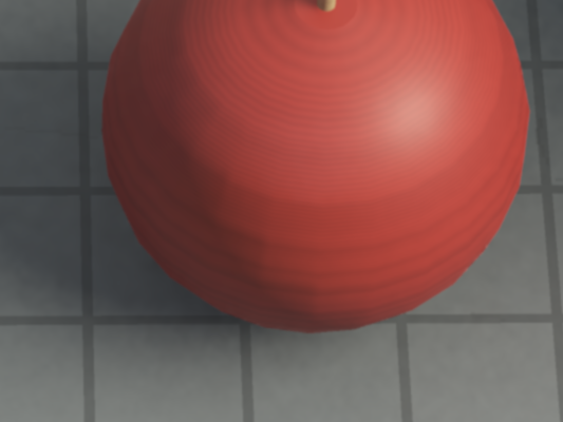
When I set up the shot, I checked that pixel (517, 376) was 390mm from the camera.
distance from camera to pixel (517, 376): 390mm
